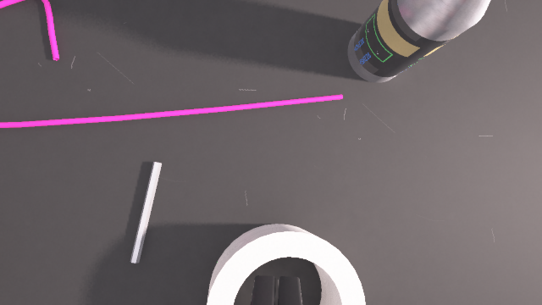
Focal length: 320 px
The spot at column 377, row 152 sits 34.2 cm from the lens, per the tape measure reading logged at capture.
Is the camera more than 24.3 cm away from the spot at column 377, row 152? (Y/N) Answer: Y
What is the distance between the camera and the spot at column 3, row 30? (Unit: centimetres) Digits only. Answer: 30
